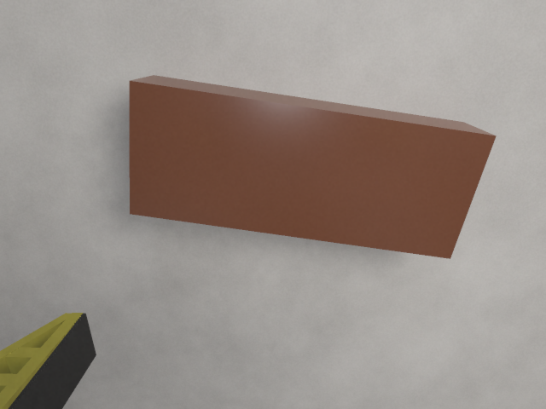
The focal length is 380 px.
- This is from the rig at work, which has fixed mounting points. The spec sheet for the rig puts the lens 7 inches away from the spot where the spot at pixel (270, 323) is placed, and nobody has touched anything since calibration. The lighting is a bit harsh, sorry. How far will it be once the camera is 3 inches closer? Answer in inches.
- 4 inches.
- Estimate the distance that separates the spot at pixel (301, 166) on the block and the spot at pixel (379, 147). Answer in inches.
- Approx. 1 inch.
